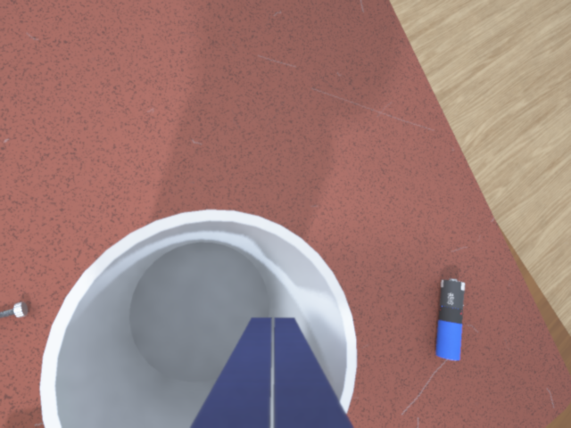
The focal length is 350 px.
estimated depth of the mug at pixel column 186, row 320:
19.4 cm.
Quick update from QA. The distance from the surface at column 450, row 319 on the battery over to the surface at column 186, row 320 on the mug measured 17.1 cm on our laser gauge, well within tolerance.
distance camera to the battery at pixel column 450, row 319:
23.5 cm.
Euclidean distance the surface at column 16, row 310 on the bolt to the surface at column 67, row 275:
2.7 cm.
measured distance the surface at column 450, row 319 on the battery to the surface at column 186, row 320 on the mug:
17.1 cm.
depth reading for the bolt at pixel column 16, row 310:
17.7 cm.
